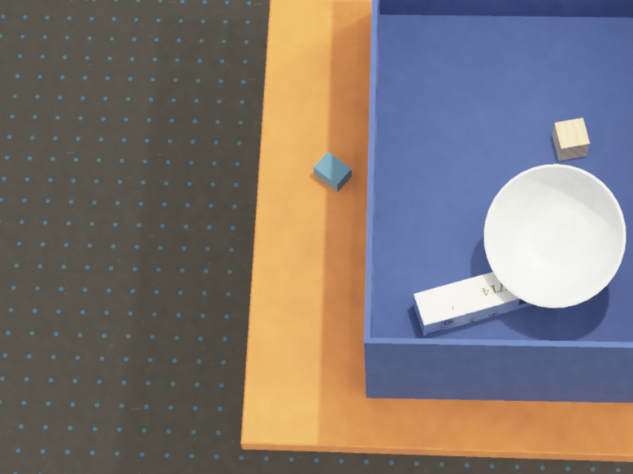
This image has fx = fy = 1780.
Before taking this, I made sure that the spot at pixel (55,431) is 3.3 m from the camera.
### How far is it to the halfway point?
1.65 m.

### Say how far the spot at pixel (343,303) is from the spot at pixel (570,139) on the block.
About 0.39 m.

